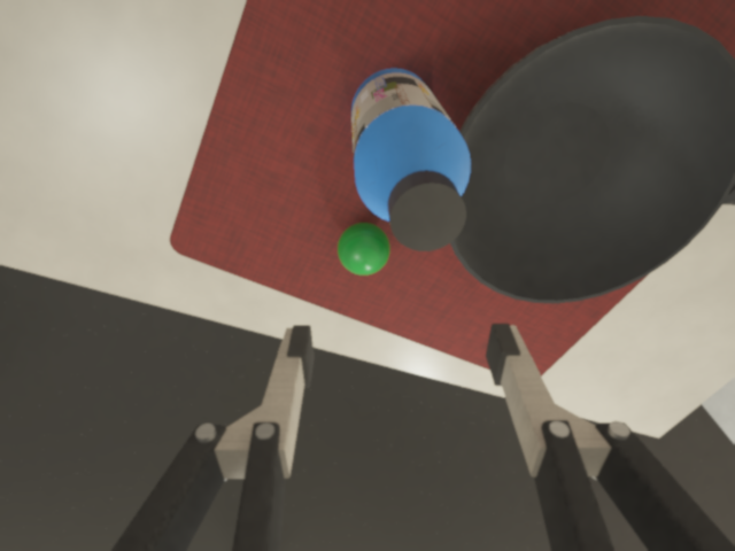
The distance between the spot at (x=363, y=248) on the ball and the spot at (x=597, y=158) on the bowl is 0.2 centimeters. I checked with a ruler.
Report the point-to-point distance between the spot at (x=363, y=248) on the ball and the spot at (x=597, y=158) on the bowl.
That 0.2 centimeters doesn't fit this picture. I'd estimate 18.2 centimeters.

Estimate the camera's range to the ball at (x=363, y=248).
Approx. 31.8 centimeters.

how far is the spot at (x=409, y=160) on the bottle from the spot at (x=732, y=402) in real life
Approx. 71 centimeters.

